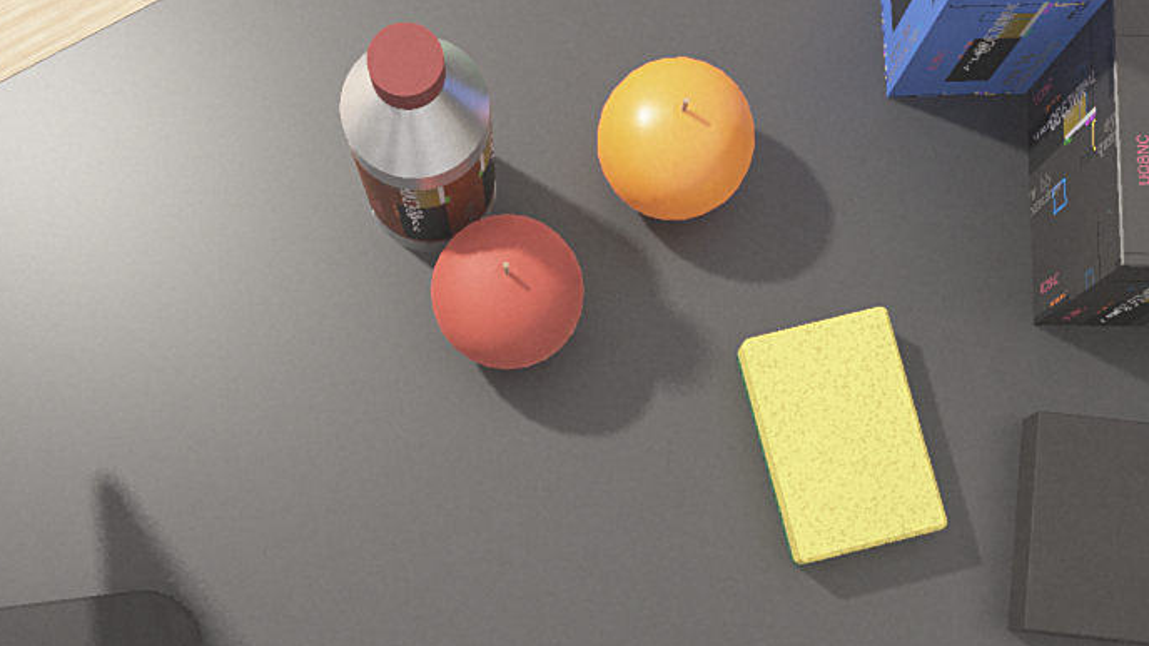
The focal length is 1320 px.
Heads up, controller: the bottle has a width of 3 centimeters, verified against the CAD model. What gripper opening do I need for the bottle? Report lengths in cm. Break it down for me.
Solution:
Physical size ≈ 3.0 cm (as stated)
There's nothing to calculate: the width is 3.0 cm.
